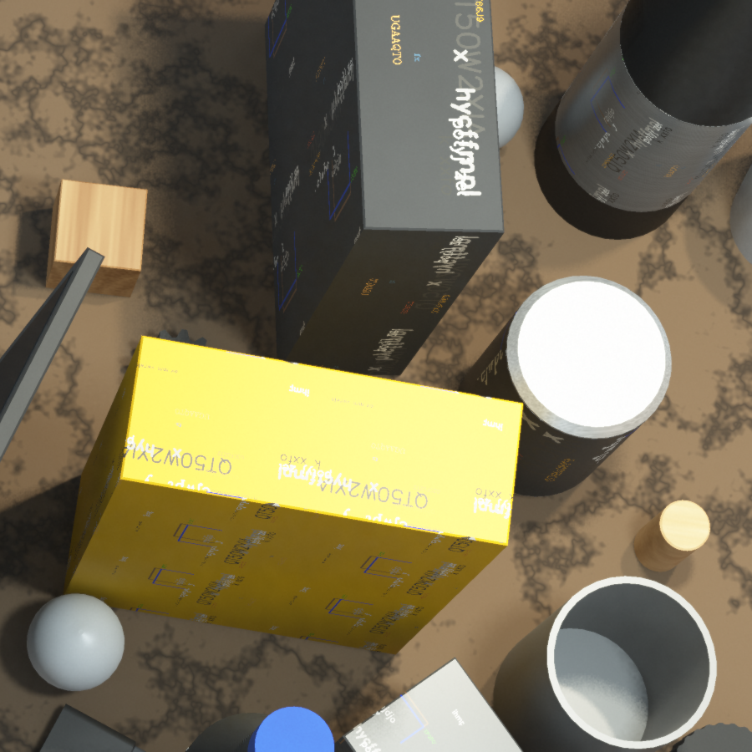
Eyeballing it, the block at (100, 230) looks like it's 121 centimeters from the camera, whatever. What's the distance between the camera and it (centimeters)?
roughly 141 centimetres
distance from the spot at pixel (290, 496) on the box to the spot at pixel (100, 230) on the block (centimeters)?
roughly 25 centimetres
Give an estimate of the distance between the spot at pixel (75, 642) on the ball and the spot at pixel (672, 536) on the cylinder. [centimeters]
roughly 28 centimetres
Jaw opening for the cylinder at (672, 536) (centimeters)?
roughly 2 centimetres
